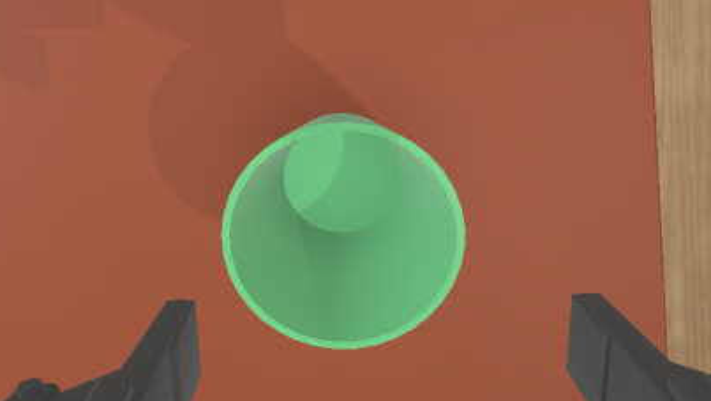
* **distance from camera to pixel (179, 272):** 13.3 inches
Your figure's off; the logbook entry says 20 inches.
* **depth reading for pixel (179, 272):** 20 inches
